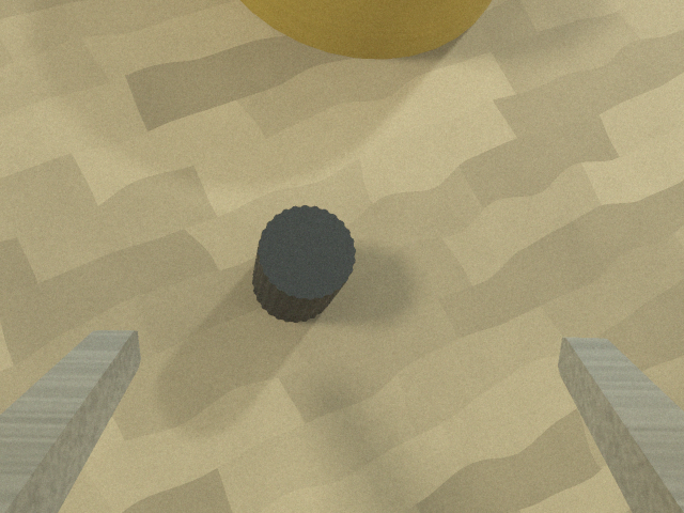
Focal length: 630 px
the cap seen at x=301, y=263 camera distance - 13.3 cm
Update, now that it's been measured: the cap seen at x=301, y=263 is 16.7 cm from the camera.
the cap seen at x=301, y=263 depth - 16.7 cm
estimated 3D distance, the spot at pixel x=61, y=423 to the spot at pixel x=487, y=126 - 18 cm
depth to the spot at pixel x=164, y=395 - 18.4 cm
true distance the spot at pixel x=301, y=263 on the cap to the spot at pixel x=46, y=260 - 8 cm
